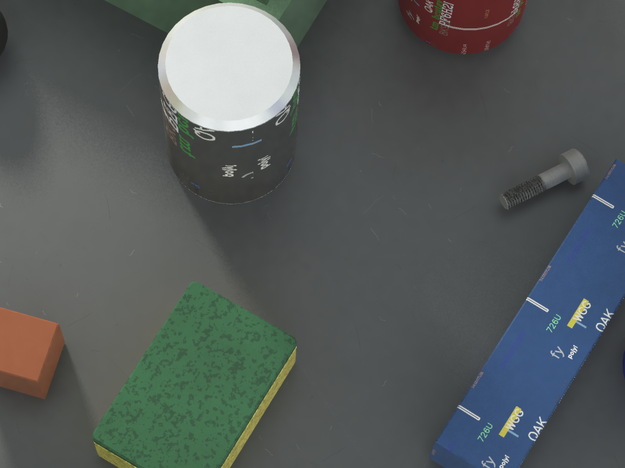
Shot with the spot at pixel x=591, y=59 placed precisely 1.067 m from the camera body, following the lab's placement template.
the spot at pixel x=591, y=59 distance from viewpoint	1.067 m.
